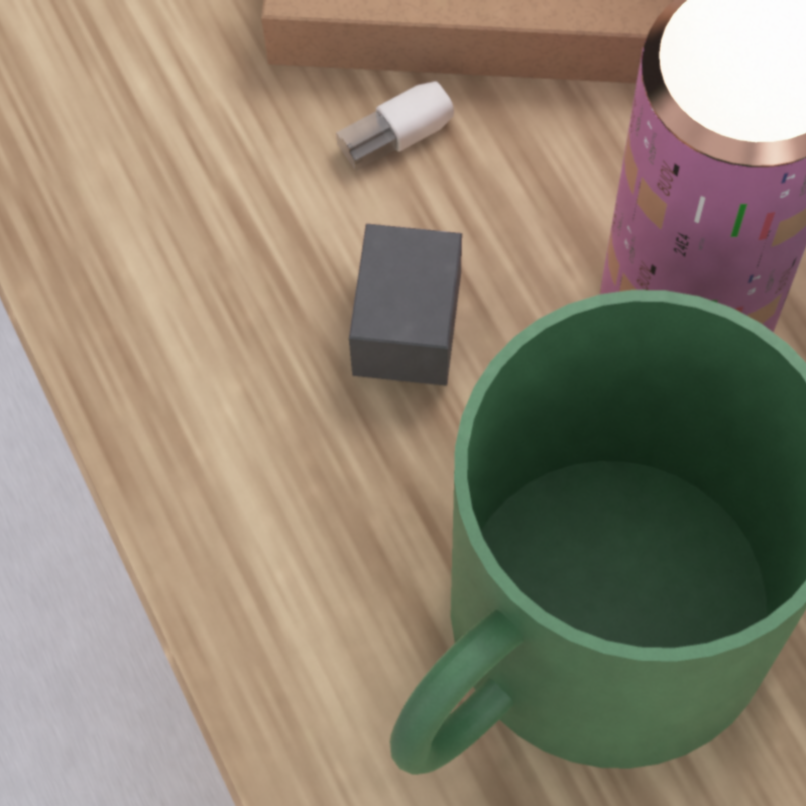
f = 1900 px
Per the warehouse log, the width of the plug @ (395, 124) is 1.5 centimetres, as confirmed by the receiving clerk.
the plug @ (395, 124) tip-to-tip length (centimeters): 3.7
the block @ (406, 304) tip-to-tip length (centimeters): 4.4
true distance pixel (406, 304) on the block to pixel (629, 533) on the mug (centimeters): 9
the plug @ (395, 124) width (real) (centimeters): 1.5
